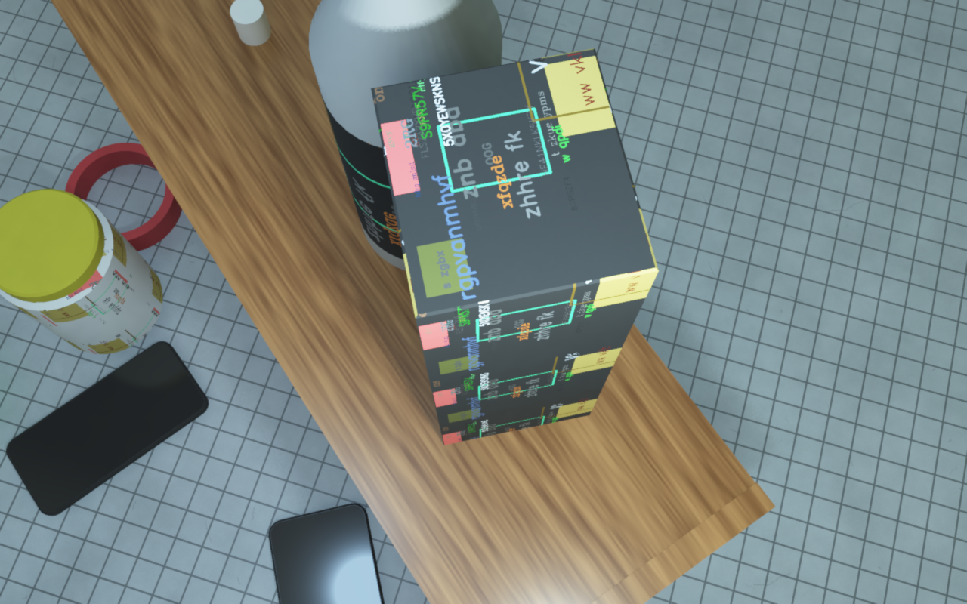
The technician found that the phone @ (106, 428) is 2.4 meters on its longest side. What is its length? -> Roughly 0.147 meters. The 2.4 meters figure must have the wrong number or unit.
